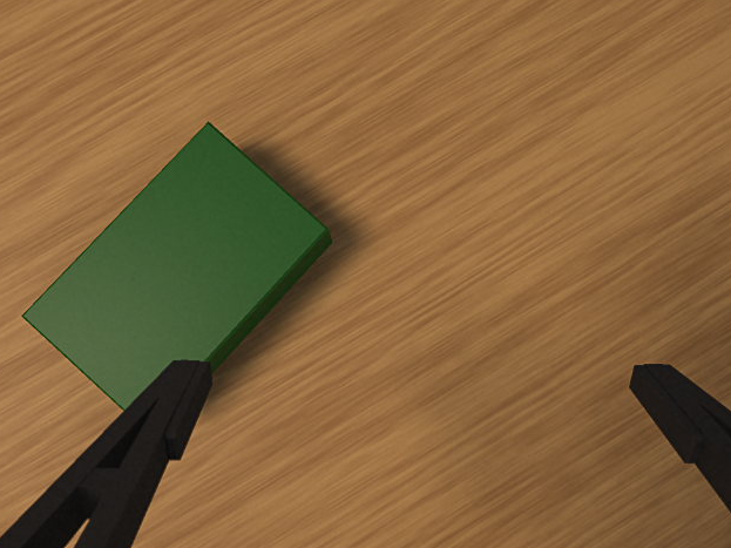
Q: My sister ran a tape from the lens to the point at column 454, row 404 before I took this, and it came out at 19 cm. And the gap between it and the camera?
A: 19 cm
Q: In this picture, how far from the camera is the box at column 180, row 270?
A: 17 cm
